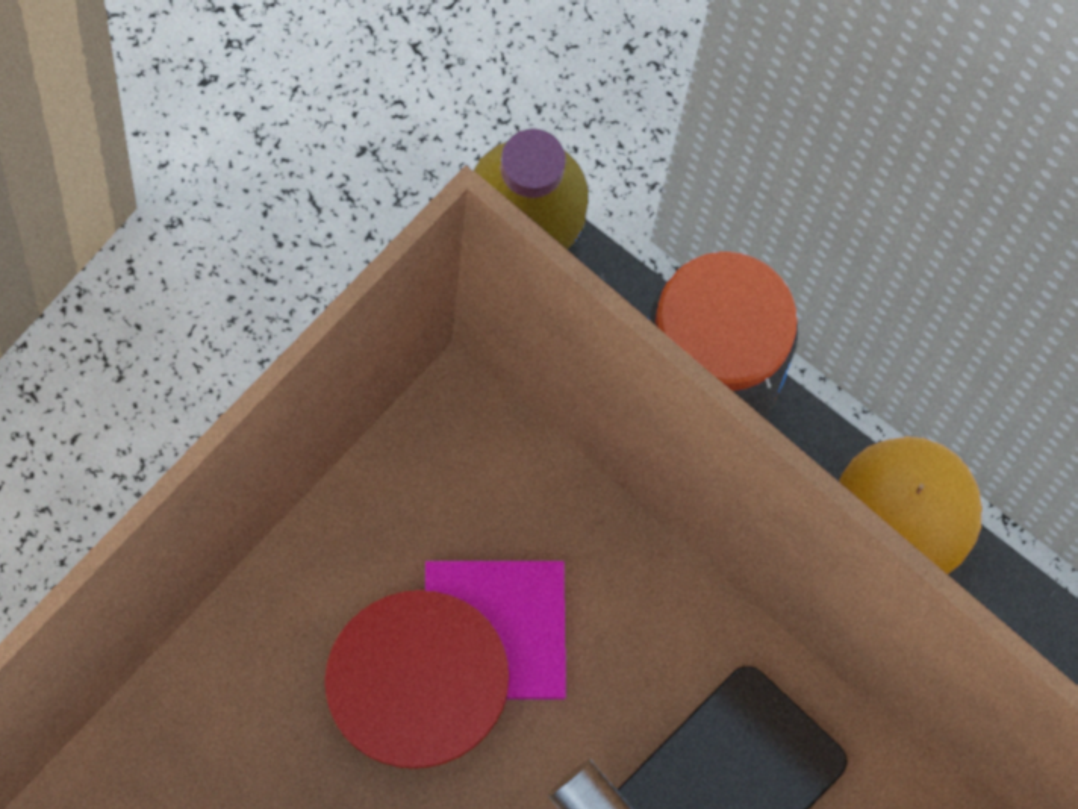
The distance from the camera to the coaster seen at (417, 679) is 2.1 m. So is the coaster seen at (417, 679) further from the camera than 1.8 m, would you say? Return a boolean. True
